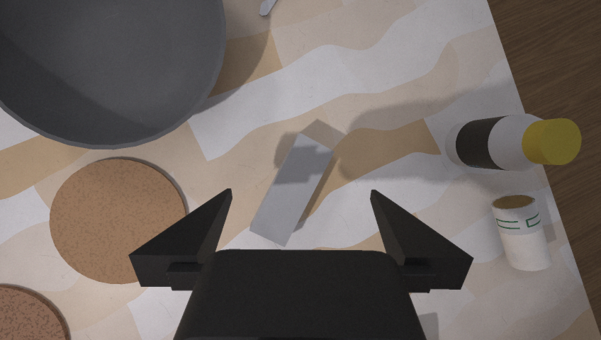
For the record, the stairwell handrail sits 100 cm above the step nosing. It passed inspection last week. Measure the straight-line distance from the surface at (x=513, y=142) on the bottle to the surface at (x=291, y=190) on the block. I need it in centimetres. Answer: Around 16.1 cm, point to point.
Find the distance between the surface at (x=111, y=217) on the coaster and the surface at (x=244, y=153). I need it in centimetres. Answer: I get 11.8 cm.
